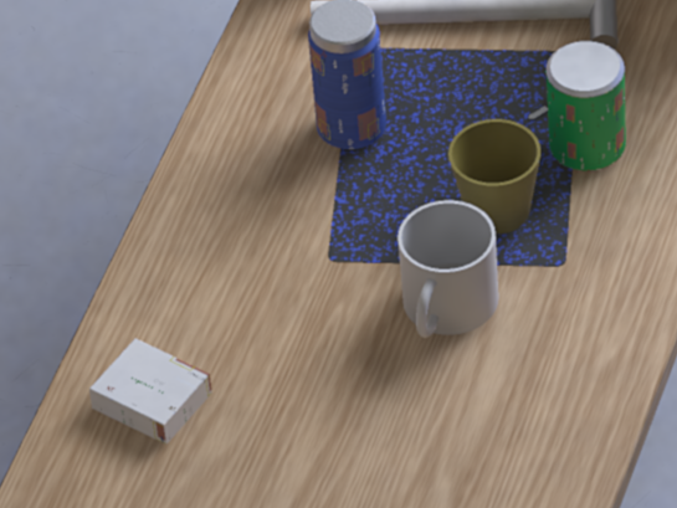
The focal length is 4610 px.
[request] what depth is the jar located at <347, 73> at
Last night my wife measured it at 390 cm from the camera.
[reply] 390 cm.
